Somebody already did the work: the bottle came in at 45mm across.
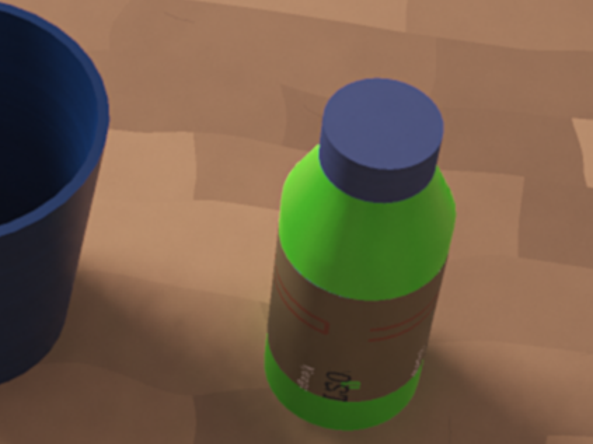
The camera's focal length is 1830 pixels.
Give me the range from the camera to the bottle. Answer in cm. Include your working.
Actual size ~ 4.5 cm, as given
Opposite edges: (277, 243), (444, 264)
Size in the image = sqrt((444 - 277)**2 + (264 - 243)**2) = 168 px
Distance from the camera = focal length * actual size / size in the image = 1830 * 4.5 / 168 = 49.0 cm
